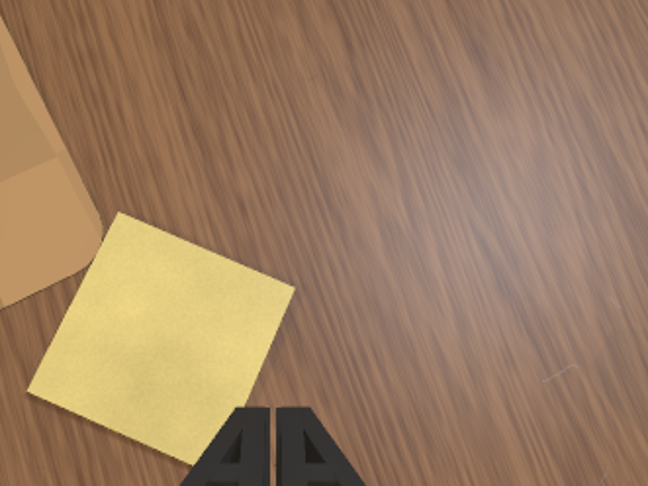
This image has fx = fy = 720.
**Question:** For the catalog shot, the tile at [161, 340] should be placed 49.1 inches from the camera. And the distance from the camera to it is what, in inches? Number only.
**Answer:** 7.8

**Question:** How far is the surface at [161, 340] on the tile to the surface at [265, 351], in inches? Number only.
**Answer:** 1.1

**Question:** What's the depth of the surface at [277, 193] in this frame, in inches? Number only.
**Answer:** 8.5

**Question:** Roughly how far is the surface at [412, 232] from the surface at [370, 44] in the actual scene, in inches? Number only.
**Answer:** 2.5

